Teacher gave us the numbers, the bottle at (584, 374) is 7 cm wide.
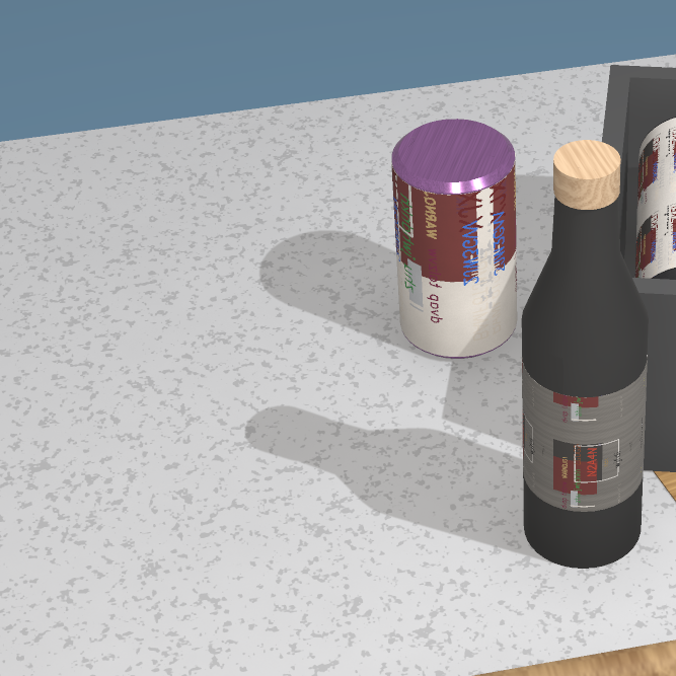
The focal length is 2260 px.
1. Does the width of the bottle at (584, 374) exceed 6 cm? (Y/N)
Y
